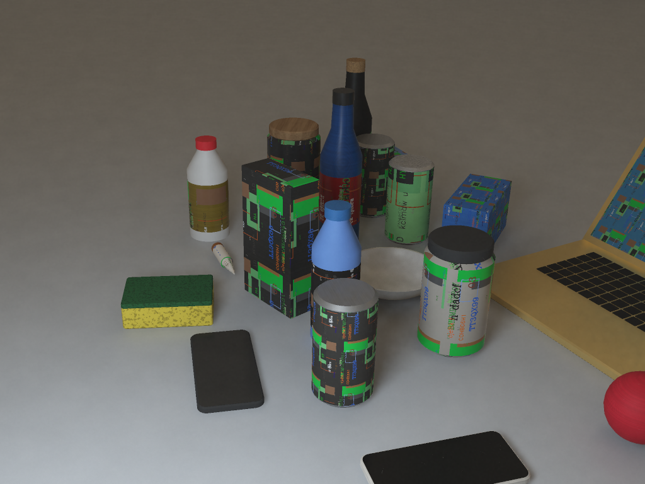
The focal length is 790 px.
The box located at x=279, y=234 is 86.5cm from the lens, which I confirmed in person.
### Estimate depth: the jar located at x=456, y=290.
Approximately 79.2cm.

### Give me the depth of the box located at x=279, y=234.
86.5cm.

